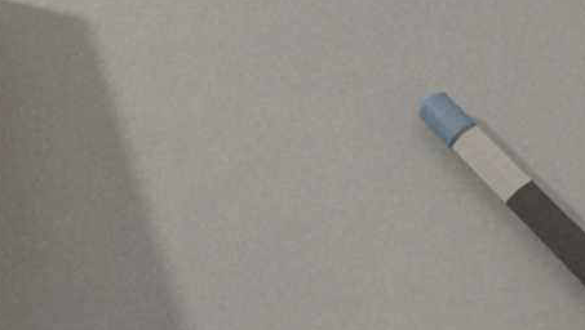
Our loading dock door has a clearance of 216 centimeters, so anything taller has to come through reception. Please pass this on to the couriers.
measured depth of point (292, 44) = 14 centimeters
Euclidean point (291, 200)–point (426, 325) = 4 centimeters
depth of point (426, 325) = 10 centimeters
